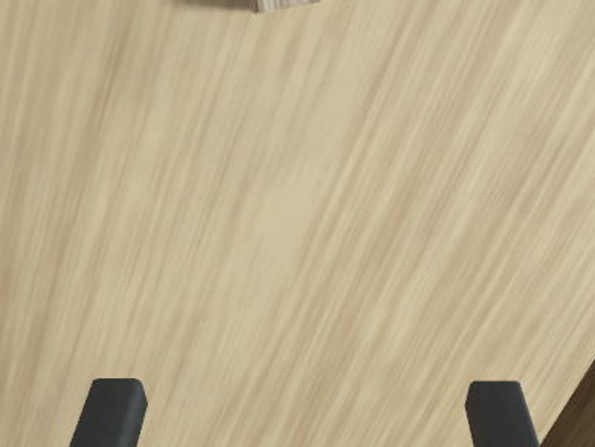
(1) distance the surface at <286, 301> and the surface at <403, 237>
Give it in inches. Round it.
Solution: 3
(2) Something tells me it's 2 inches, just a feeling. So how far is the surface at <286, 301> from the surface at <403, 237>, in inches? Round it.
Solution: 3
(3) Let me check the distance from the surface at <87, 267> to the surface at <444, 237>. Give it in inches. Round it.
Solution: 7
